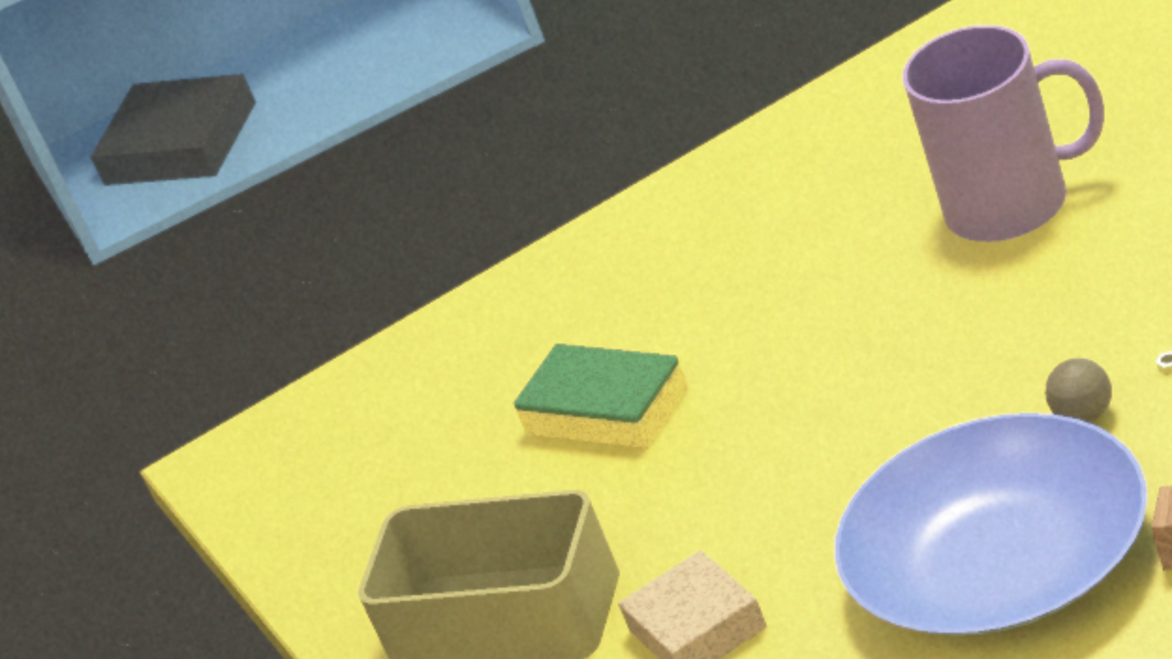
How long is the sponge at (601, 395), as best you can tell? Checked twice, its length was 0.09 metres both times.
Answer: 0.09 metres.
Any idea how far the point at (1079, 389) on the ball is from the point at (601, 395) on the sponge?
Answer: 0.28 metres.
